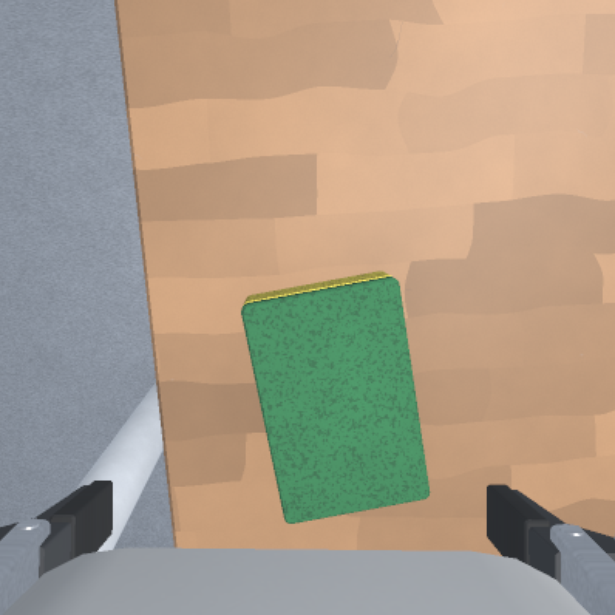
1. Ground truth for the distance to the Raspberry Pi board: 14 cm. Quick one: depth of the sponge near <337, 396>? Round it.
~21 cm
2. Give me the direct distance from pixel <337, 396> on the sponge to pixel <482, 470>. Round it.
~10 cm
